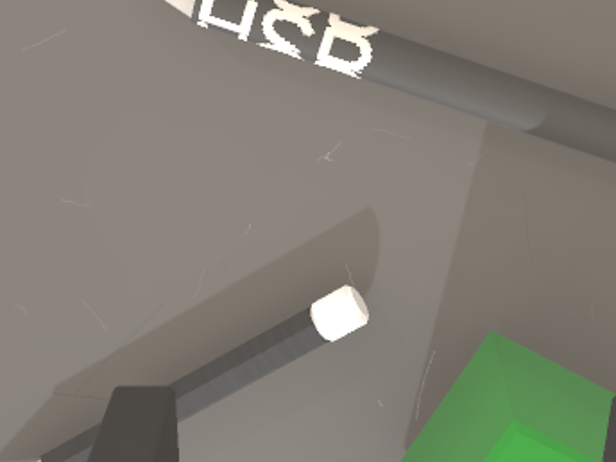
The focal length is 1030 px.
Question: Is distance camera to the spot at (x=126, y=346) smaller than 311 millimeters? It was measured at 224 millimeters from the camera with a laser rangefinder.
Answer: Yes.

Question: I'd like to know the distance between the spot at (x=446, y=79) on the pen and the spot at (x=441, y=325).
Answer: About 56 millimeters.

